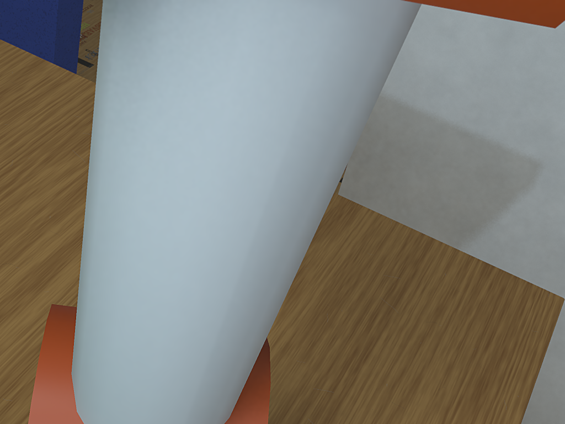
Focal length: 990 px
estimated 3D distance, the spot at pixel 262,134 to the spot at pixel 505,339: 25 inches.
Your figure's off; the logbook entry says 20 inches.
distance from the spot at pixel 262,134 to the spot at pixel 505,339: 20 inches.
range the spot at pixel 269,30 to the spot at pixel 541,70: 37 inches.
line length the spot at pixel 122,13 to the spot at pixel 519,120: 38 inches.
